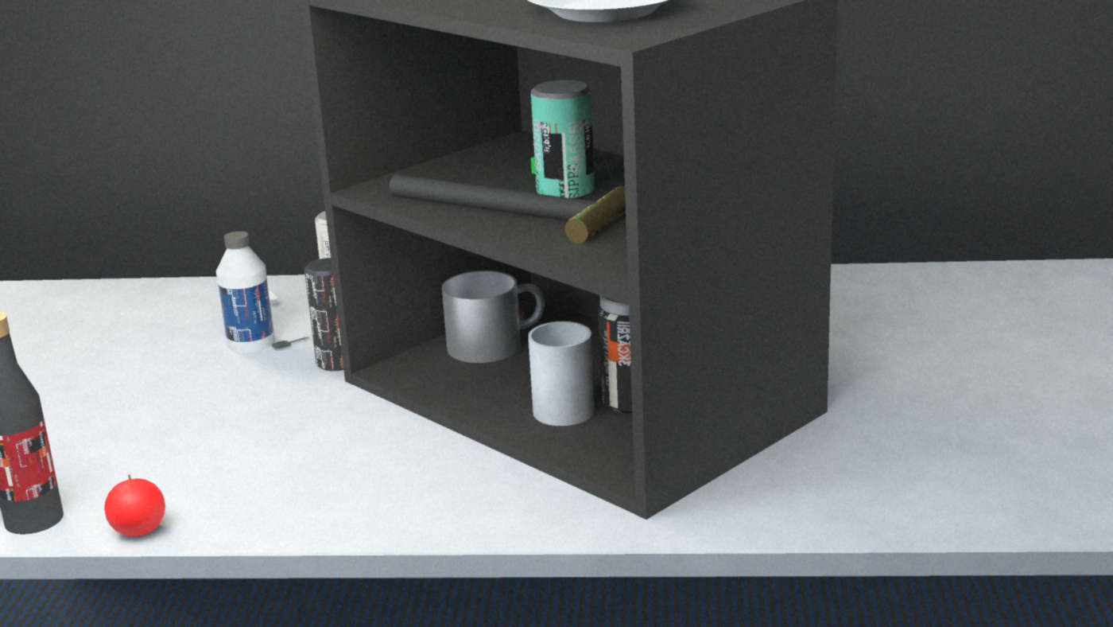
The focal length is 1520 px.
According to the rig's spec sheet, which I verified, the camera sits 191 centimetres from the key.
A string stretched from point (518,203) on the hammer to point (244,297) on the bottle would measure 45 centimetres.
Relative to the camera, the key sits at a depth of 191 centimetres.
